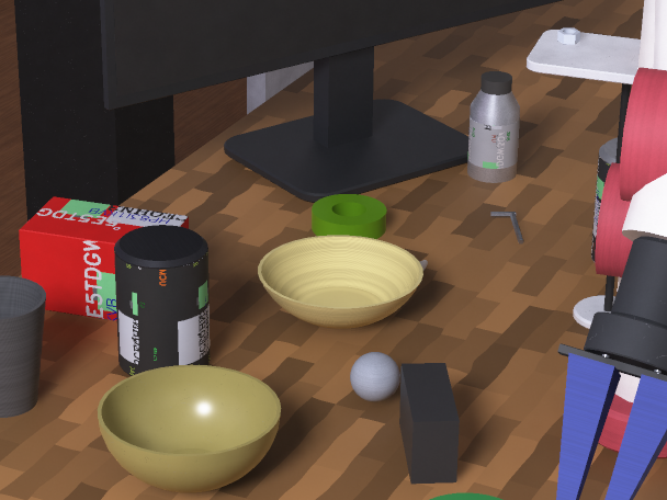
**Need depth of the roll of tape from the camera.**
2.02 m

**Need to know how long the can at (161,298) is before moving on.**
0.11 m

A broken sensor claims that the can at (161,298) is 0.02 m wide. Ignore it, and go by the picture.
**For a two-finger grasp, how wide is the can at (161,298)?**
0.07 m

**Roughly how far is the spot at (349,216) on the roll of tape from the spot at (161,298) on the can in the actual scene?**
0.36 m

